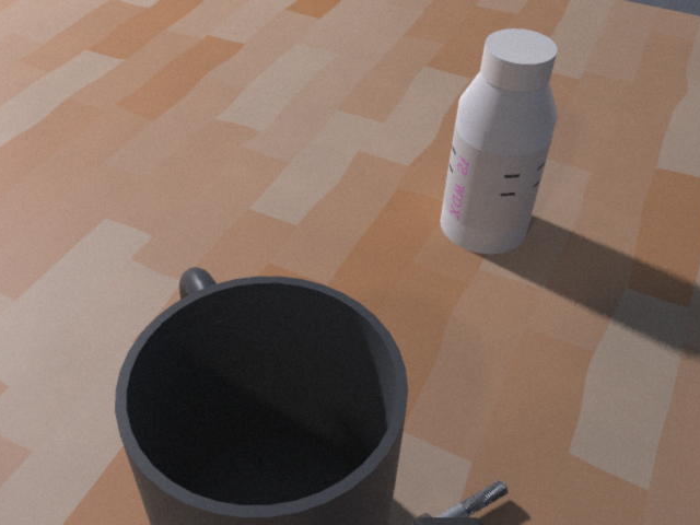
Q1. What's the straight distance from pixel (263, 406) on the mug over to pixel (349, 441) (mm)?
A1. Approximately 34 millimetres

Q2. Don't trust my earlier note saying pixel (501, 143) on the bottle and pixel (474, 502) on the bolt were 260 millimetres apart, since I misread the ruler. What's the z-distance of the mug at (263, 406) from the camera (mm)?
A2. Approximately 276 millimetres

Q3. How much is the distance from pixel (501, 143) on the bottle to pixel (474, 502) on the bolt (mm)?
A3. Approximately 151 millimetres

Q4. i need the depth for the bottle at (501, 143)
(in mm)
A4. Approximately 329 millimetres

